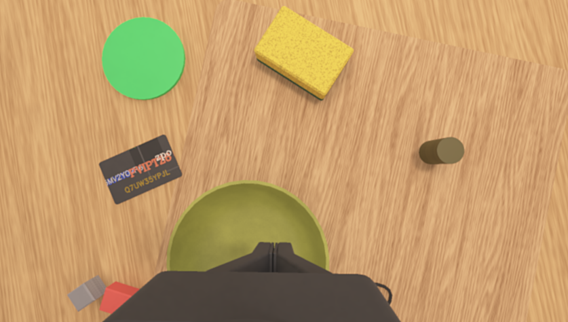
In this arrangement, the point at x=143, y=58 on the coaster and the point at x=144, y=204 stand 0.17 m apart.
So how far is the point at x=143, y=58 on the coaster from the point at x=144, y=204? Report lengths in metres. 0.17 m
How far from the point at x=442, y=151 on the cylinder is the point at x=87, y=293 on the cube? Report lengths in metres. 0.401 m
